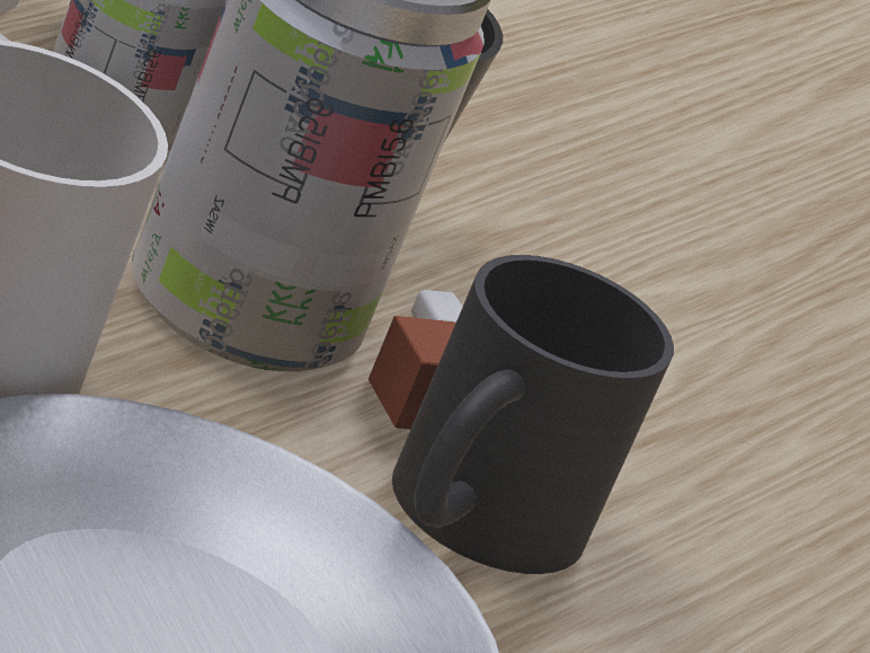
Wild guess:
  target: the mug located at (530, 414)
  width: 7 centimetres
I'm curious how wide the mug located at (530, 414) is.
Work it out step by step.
Depth ≈ 115.4 cm
Edges: (435, 372), (625, 457)
Span in pixels = sqrt((625 - 435)^2 + (457 - 372)^2) = 208 px
Focal length ≈ 3750 px
Physical span = depth * span in pixels / focal length = 115.4 * 208 / 3750 = 6.4 cm
